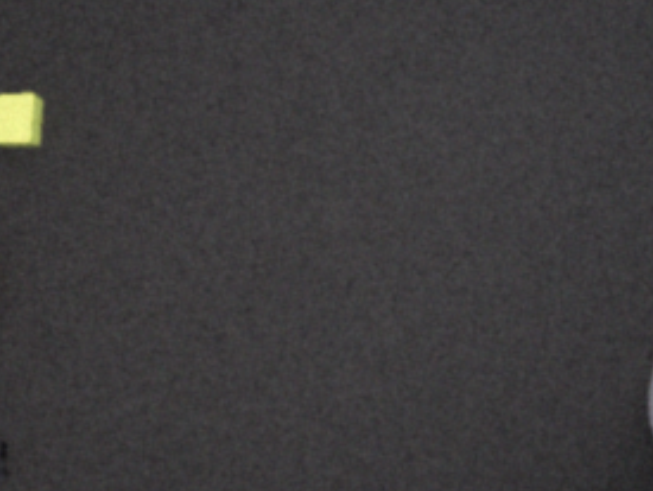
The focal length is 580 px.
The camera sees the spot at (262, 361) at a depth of 26 centimeters.
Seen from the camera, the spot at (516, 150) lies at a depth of 28 centimeters.
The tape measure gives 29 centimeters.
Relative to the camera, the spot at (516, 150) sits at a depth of 29 centimeters.
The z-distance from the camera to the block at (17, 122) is 23 centimeters.
